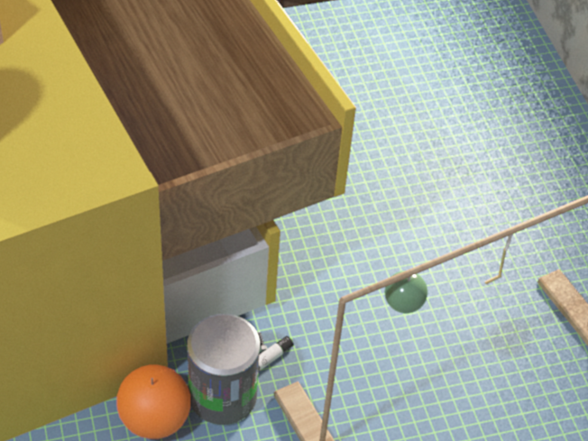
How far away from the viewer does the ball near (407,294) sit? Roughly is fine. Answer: 111 cm
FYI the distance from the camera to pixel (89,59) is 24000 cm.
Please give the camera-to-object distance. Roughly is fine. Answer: I think there's been a mix-up: it looks like 140 cm, not 24000 cm.
